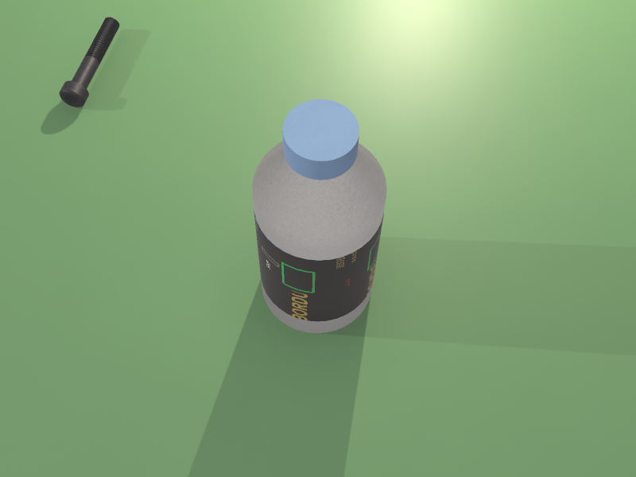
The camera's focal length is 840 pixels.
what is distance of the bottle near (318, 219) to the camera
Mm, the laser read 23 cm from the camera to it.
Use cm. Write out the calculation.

Distance ≈ 23.0 cm (given)
So the depth is 23.0 cm.
